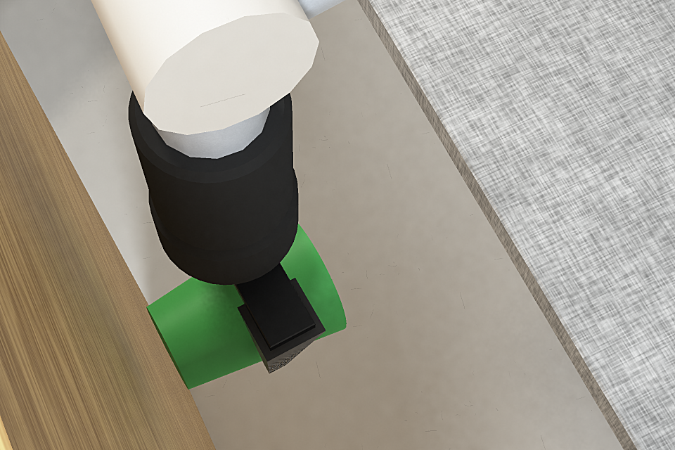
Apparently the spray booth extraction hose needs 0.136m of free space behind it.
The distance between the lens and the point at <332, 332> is 0.64m.
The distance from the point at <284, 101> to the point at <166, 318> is 0.23m.
